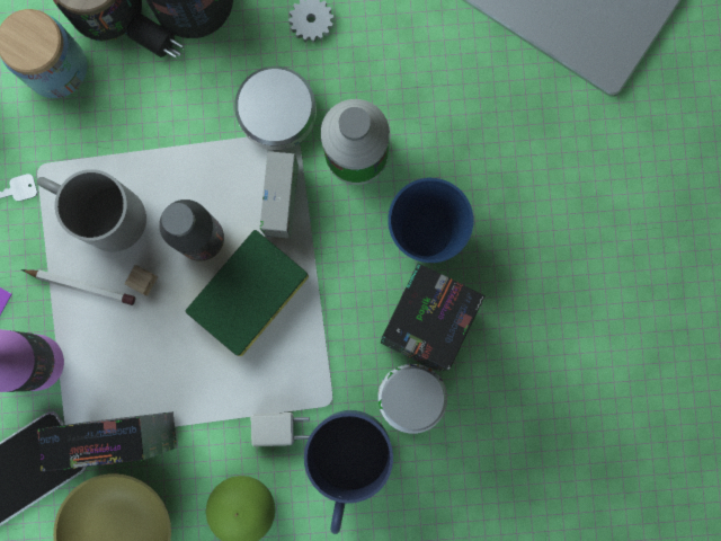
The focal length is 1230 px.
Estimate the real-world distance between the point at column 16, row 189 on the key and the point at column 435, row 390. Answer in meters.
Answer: Roughly 0.507 meters in a straight line.
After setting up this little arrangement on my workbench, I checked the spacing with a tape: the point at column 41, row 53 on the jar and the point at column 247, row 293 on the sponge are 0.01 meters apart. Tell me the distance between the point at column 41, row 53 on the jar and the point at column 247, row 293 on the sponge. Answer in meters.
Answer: About 0.316 meters, going by the photo. Is 0.01 meters a typo?
